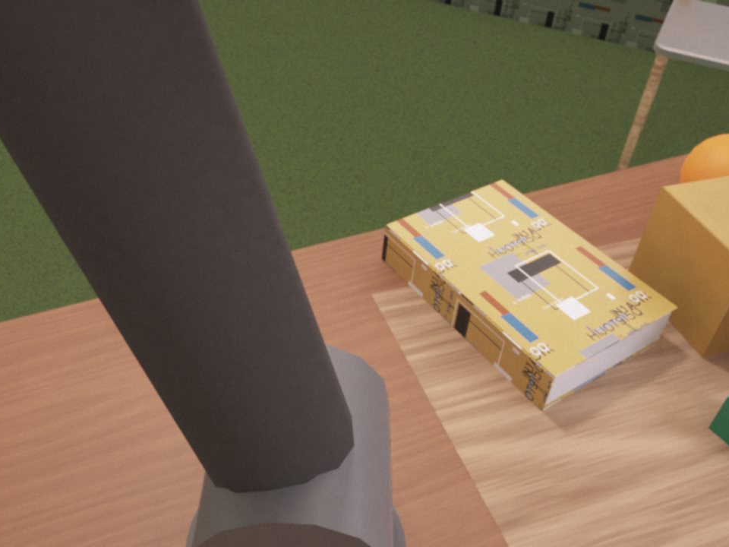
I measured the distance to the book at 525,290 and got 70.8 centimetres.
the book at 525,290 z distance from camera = 70.8 centimetres
